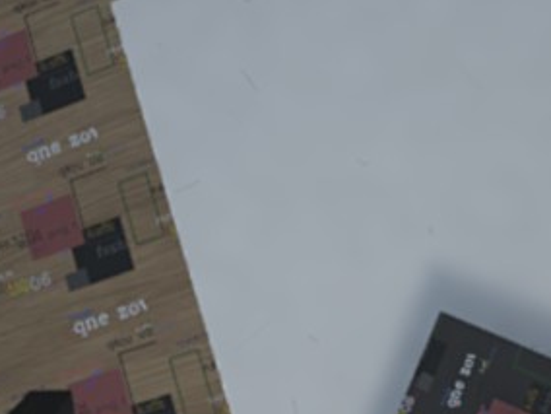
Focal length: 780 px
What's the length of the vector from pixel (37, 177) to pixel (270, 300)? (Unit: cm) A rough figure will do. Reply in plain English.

Looks like 91 centimetres.

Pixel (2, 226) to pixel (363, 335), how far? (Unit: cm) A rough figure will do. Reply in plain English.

Around 97 centimetres, point to point.

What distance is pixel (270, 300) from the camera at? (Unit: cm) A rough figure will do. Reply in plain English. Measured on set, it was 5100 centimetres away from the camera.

I think there's been a mix-up: it looks like 46 centimetres, not 5100 centimetres.

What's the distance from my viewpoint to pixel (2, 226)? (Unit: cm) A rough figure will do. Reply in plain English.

About 129 centimetres.

